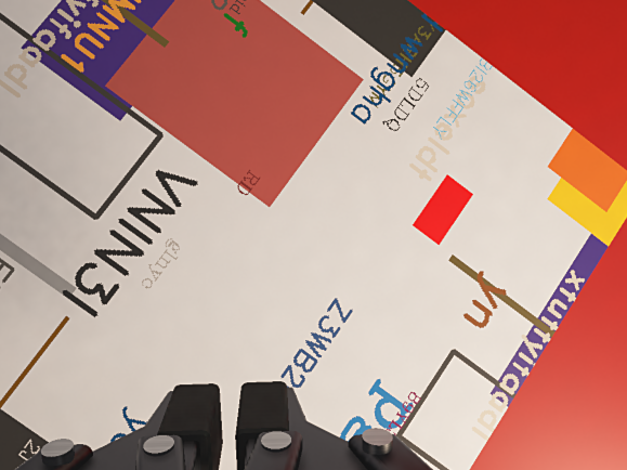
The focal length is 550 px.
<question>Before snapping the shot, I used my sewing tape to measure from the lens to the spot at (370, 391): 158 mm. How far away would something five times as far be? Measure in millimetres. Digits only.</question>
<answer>790</answer>
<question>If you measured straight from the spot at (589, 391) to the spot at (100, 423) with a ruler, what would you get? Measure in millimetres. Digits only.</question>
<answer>141</answer>
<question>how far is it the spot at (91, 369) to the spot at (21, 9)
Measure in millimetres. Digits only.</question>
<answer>101</answer>
